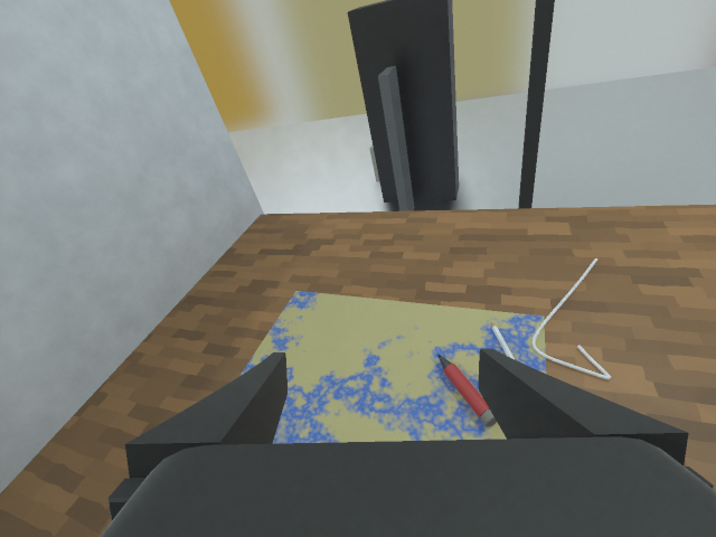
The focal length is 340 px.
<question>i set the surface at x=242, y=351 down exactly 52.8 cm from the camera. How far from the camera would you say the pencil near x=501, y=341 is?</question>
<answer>roughly 43.5 cm</answer>
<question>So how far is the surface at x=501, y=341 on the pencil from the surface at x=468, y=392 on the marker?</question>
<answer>roughly 9 cm</answer>
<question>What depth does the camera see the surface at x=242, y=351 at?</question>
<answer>52.8 cm</answer>
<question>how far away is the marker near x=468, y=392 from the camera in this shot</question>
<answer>roughly 38.3 cm</answer>
